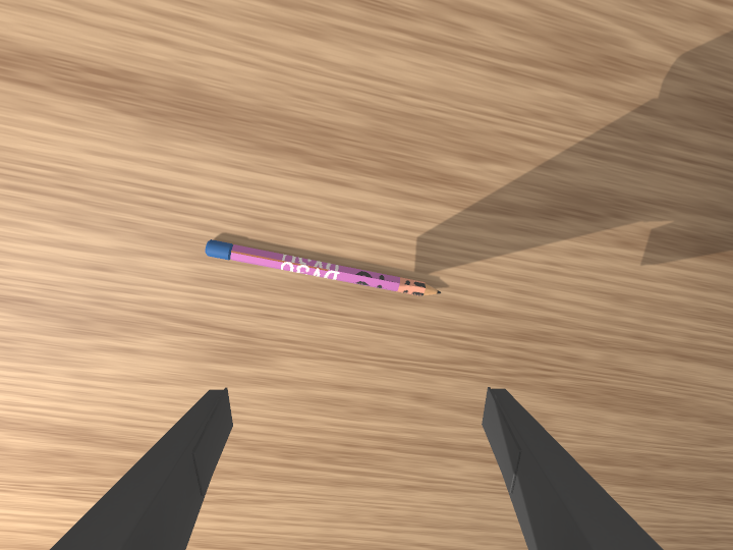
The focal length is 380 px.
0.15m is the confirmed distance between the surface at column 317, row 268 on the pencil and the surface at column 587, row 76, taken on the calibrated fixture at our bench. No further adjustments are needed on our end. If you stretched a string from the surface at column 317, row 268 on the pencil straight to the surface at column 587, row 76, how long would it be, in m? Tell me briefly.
According to the information above, 0.15m.

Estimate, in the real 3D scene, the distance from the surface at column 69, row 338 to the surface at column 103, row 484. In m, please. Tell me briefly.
I get 0.103m.

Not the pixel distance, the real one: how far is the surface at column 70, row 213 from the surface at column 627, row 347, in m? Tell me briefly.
It comes to 0.303m.

